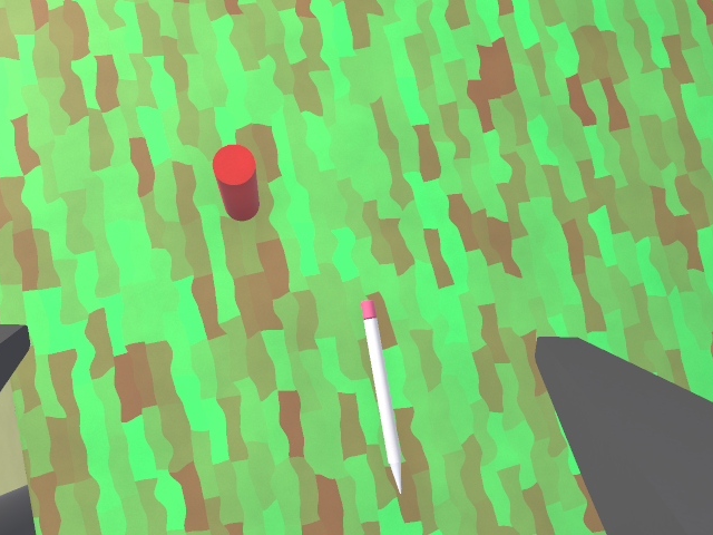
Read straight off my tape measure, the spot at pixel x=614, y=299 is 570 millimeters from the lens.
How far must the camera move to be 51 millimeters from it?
519 millimeters
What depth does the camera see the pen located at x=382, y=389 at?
527 millimeters
